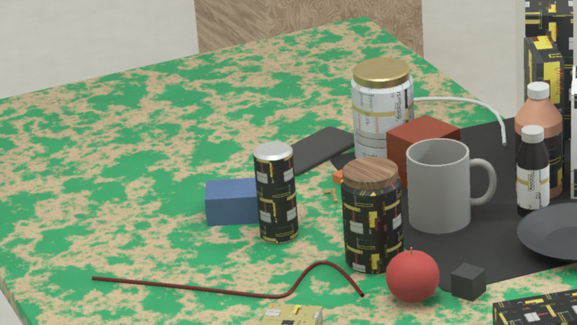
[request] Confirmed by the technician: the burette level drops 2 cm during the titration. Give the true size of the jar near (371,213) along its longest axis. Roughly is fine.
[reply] roughly 15 cm
